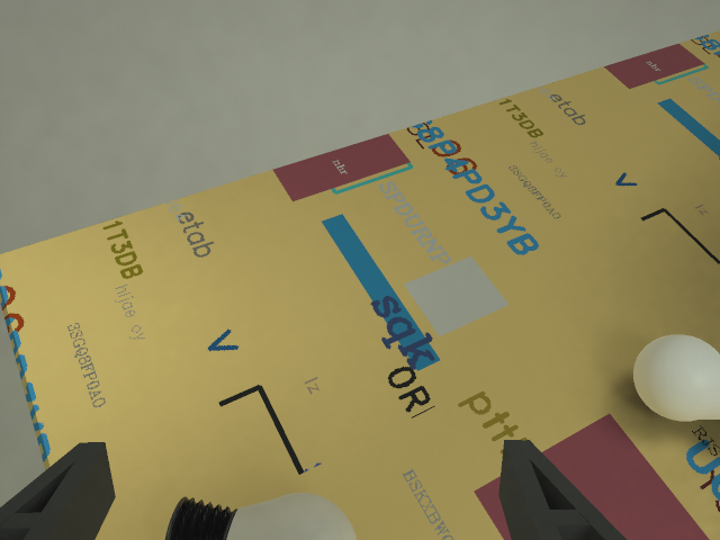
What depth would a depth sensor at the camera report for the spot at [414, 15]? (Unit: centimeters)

approximately 181.7 centimeters

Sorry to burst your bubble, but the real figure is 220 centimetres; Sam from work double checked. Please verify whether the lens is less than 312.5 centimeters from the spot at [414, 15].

yes

